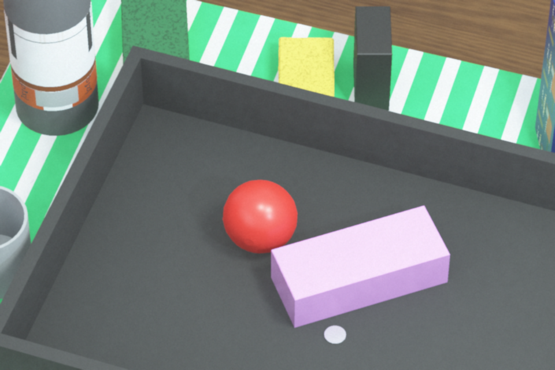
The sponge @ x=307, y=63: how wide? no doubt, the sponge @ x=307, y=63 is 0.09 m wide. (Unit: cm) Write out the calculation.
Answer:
Physical span = 9.0 cm (given)
There's nothing to calculate: the width is 9.0 cm.
